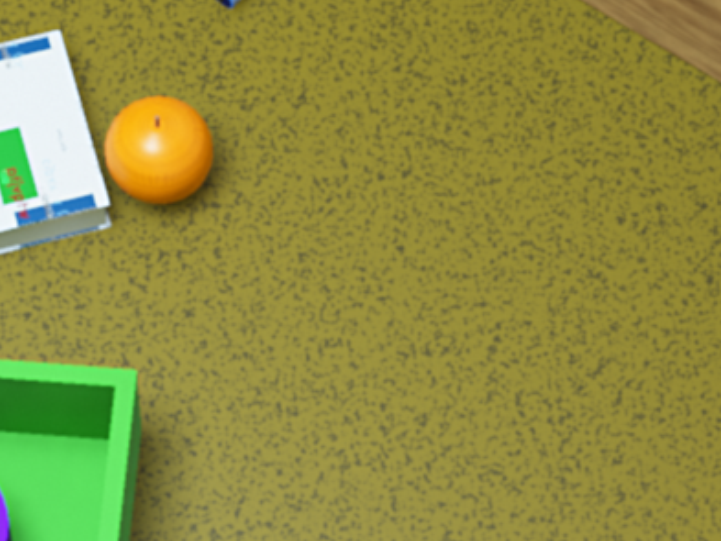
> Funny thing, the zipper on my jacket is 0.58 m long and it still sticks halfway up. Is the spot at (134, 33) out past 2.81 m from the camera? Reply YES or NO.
NO
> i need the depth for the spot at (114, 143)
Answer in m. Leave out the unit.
2.31
